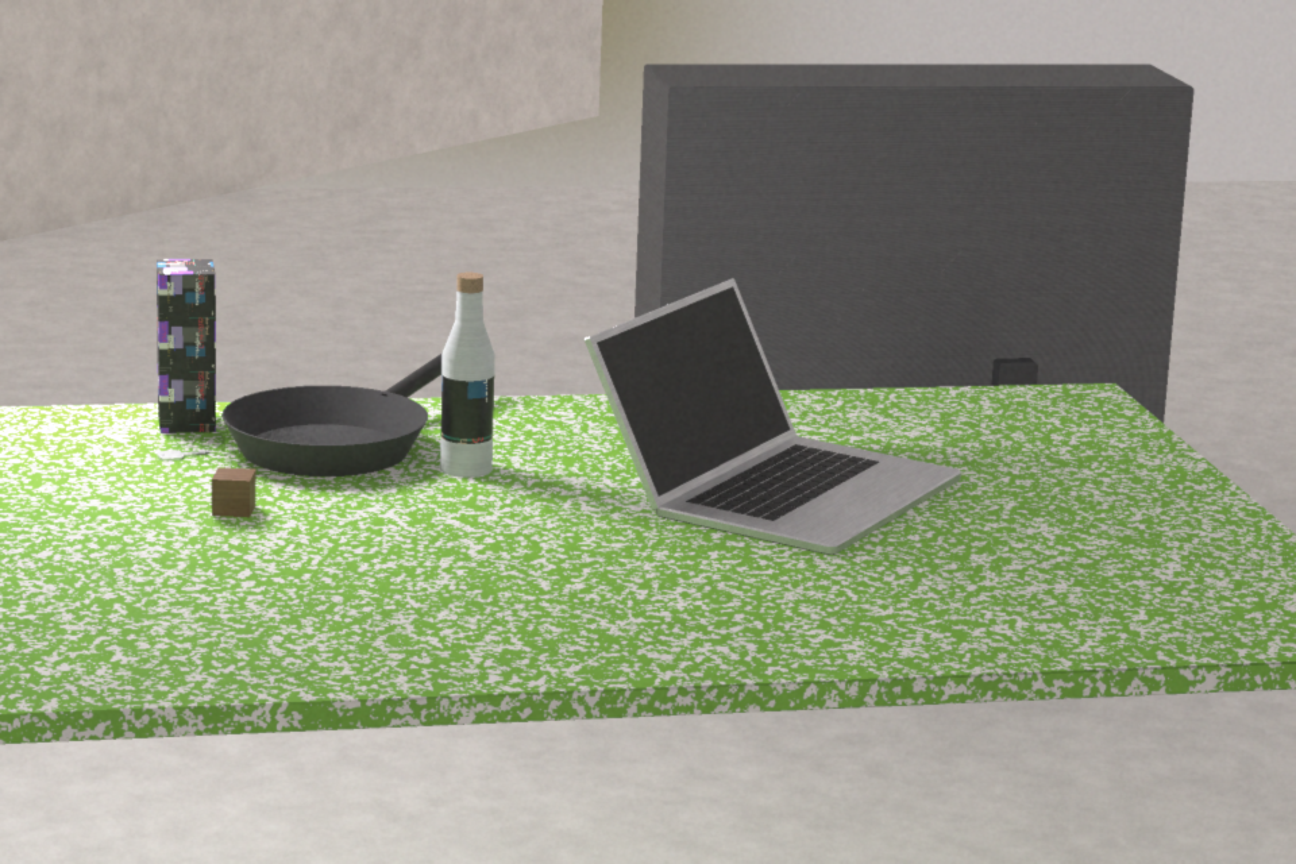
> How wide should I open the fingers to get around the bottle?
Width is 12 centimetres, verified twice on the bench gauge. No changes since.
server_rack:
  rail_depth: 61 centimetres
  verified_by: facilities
12 centimetres.
